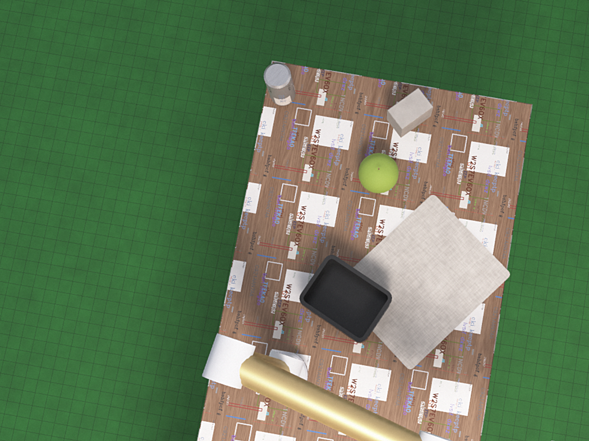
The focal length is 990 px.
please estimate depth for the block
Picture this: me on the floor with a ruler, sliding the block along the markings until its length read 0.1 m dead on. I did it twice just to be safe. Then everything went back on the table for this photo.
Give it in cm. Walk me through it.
True span ~ 10.0 cm (from the question)
Opposite edges: (391, 125), (427, 99)
Apparent span = sqrt((427 - 391)**2 + (125 - 99)**2) = 44 px
Distance from the camera = focal length * true span / apparent span = 990 * 10.0 / 44 = 225.0 cm
